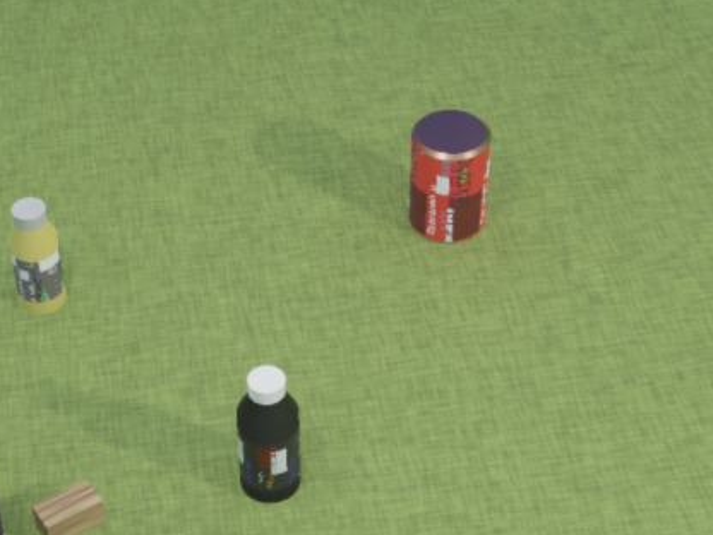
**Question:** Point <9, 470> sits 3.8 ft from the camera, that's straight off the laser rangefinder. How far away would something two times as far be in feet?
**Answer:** 7.6 ft

